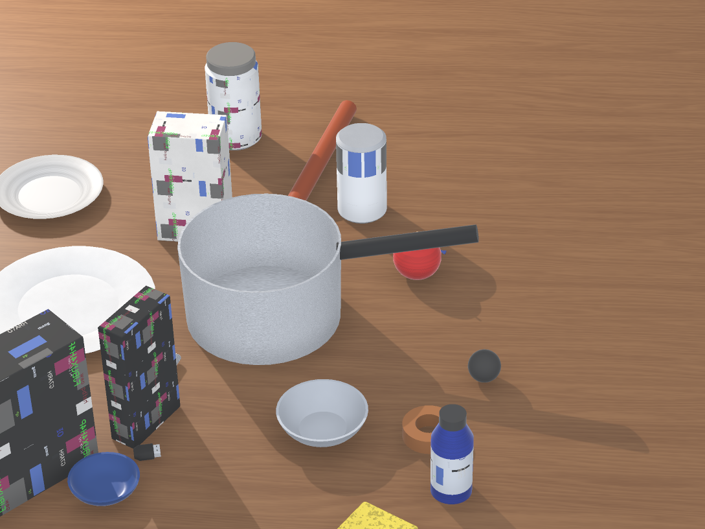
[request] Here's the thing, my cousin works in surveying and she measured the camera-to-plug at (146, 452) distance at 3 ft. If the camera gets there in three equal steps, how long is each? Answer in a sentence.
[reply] Going by the figure you gave, it's 1 ft.
